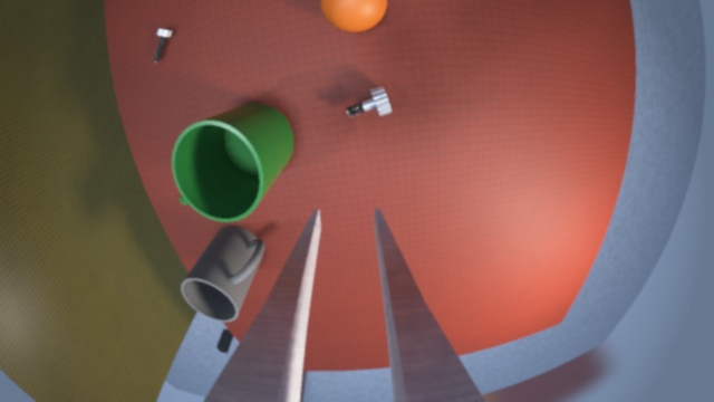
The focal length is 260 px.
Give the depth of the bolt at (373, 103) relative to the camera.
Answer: 22.5 cm
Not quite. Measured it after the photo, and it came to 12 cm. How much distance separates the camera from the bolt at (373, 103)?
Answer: 12 cm
